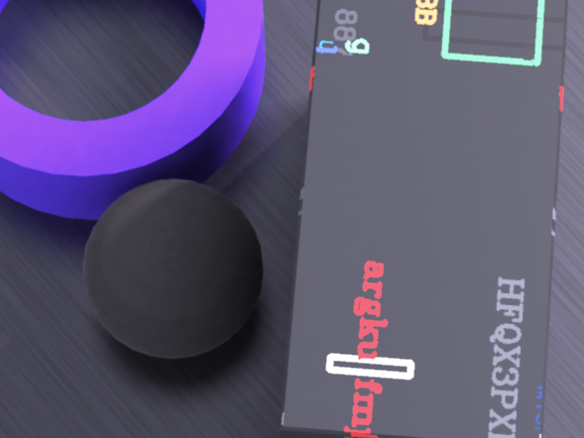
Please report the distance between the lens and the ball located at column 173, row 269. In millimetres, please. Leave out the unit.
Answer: 757
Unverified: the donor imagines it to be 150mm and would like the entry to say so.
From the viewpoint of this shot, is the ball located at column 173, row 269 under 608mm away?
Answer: no
